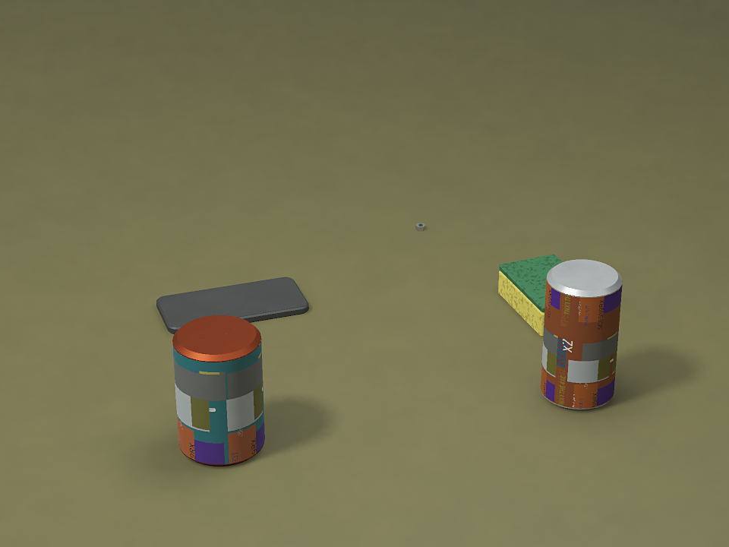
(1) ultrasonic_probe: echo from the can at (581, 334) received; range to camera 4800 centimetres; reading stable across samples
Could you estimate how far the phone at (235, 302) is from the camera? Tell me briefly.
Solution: The depth is 170 centimetres.
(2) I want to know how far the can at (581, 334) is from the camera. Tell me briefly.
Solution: 4800 centimetres can't be right. It looks like about 149 centimetres.
